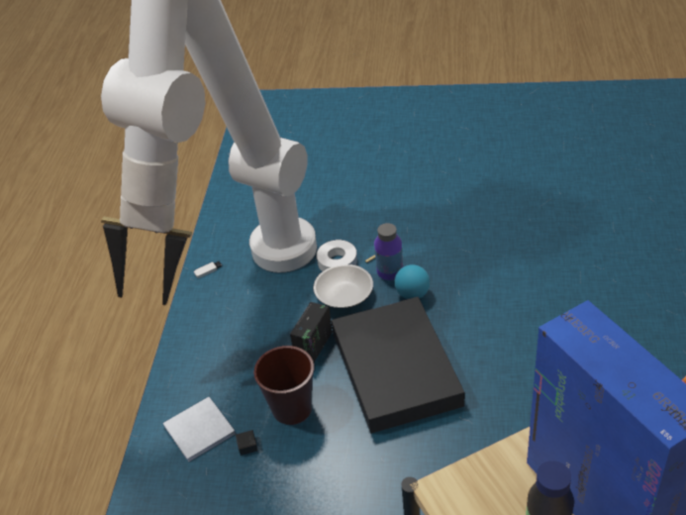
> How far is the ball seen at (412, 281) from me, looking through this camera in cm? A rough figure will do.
143 cm
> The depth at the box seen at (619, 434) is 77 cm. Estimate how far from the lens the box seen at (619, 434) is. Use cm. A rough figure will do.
77 cm
